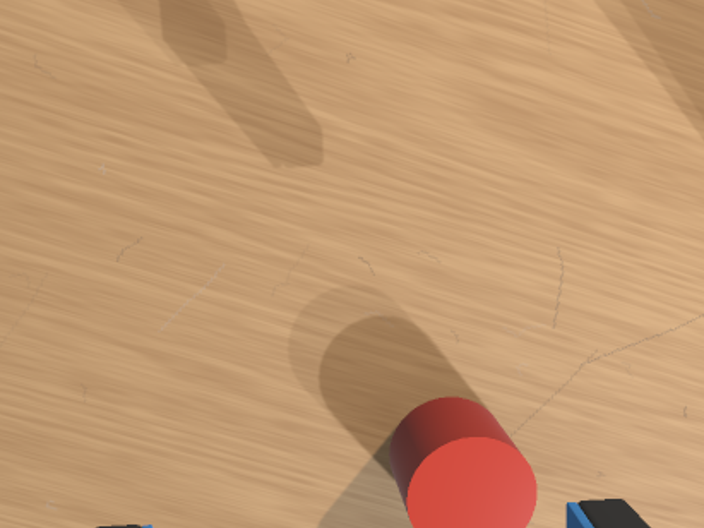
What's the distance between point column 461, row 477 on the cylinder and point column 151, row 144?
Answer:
Approx. 4.5 inches
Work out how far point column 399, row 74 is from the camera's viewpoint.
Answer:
Approx. 8.8 inches
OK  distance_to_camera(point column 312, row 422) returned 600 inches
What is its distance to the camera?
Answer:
That 600 inches doesn't fit this picture. I'd estimate 9.4 inches.
